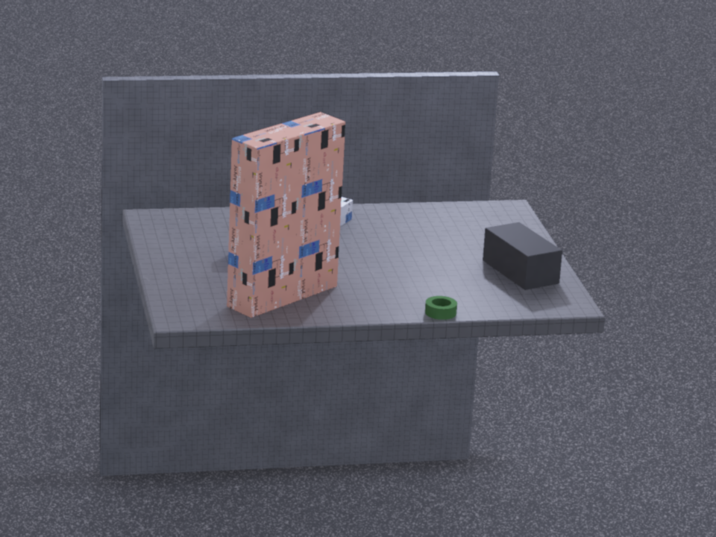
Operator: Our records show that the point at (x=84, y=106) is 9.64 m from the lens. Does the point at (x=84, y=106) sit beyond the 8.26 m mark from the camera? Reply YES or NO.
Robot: YES.
